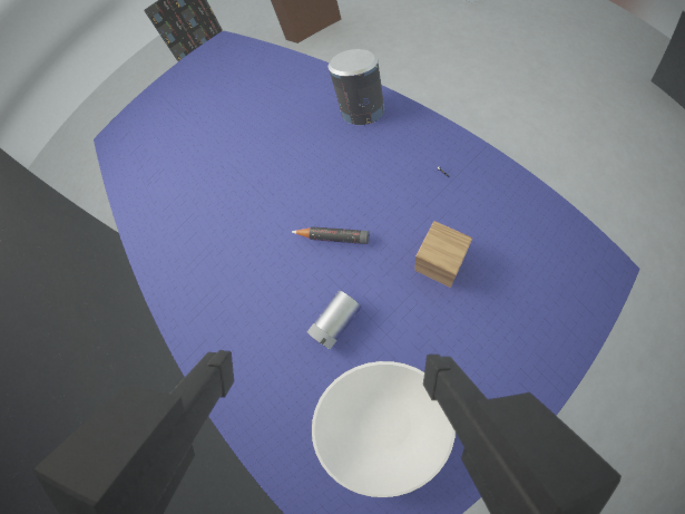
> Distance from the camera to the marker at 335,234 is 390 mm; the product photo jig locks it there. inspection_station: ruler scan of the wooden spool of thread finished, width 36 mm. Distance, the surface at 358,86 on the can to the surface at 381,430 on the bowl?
approx. 446 mm
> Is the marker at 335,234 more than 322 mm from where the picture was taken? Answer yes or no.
yes
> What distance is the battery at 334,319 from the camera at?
approx. 333 mm
